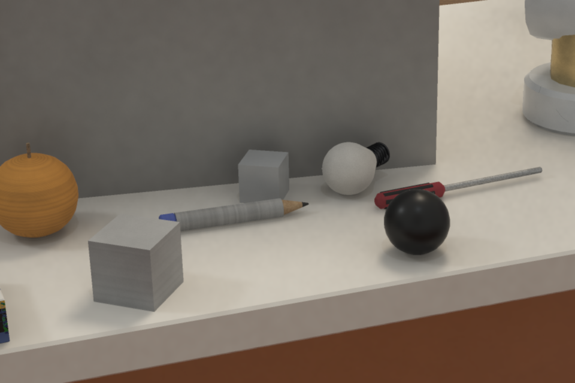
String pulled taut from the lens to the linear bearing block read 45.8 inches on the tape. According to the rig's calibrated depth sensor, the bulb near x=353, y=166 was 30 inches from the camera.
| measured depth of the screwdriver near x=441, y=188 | 30.2 inches |
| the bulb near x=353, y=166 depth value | 30 inches |
